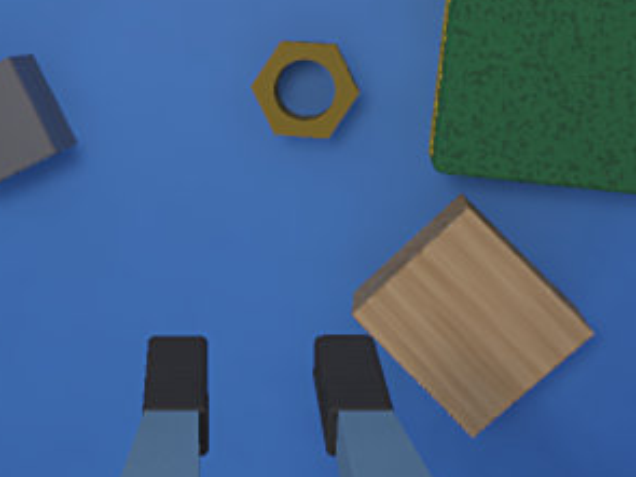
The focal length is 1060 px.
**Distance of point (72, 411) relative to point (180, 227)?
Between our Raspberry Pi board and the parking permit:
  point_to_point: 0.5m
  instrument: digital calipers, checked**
0.068m

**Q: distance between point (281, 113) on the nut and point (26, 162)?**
0.072m

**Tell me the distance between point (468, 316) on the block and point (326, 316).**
0.046m

